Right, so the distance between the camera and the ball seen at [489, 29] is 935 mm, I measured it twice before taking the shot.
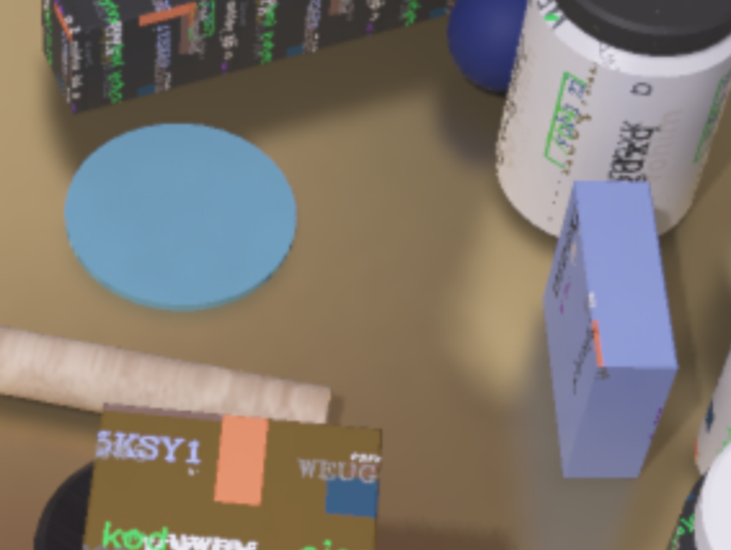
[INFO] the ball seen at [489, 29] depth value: 935 mm.
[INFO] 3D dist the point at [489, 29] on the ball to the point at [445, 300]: 118 mm.
